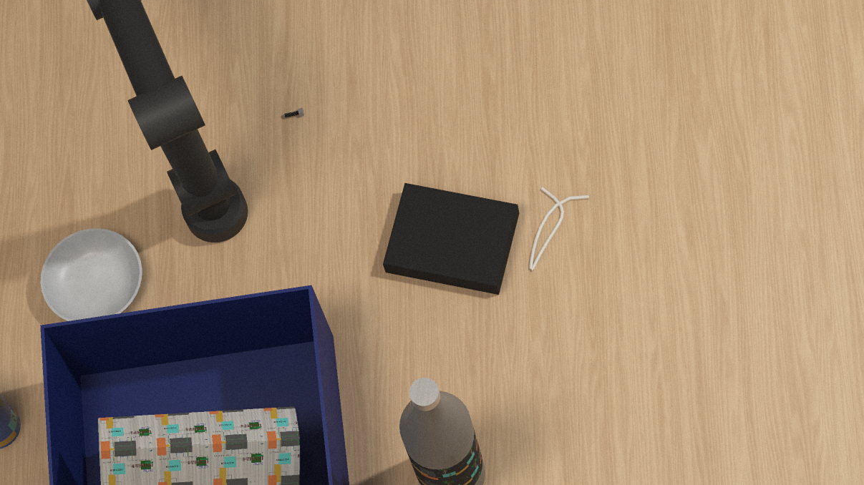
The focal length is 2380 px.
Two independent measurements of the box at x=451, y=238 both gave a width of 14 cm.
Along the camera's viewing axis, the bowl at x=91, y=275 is 282 cm out.
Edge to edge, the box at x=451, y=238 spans 14 cm.
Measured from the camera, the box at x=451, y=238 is 277 cm away.
